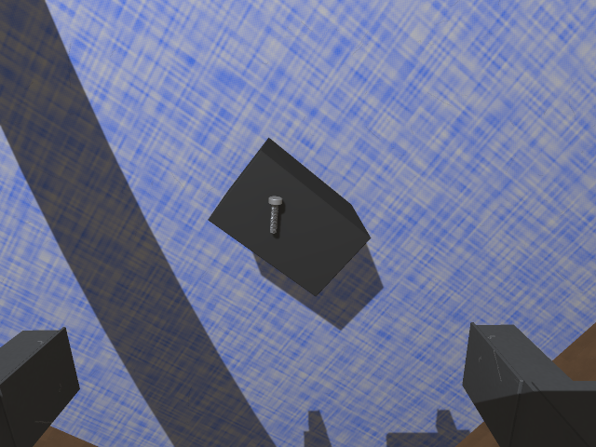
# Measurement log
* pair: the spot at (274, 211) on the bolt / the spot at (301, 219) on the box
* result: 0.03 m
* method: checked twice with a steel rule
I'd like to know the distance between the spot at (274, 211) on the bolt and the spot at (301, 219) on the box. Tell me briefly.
0.03 m
